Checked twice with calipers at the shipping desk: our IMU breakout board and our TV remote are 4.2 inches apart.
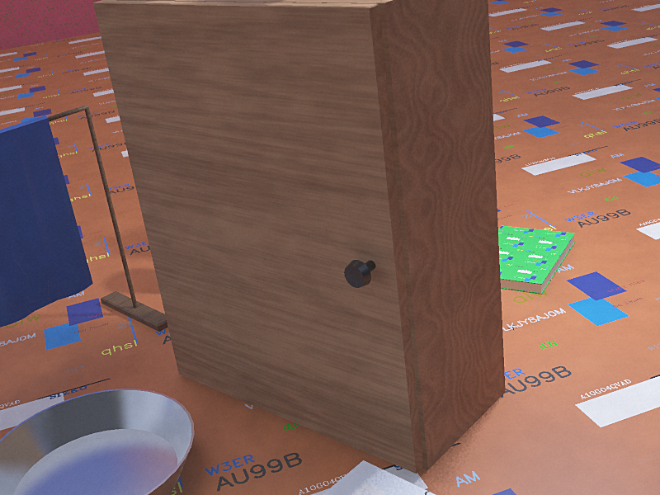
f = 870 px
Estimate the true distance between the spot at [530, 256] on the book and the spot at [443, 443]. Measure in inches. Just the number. 18.1
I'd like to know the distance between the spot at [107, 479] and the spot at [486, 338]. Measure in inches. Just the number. 18.1
